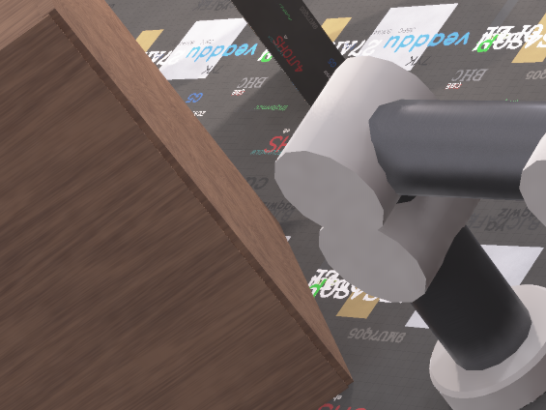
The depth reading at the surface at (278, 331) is 2.03 m.
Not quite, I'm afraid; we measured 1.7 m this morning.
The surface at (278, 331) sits 1.7 m from the camera.
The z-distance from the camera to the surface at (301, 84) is 2.03 m.
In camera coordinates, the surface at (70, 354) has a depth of 1.67 m.
